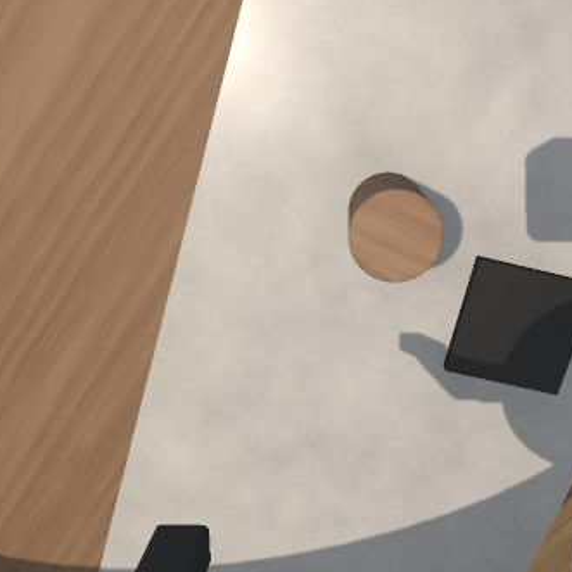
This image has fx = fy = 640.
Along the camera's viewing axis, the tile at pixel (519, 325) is 32 cm out.
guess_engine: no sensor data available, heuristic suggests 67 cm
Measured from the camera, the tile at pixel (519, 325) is 32 cm away.
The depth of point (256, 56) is 31 cm.
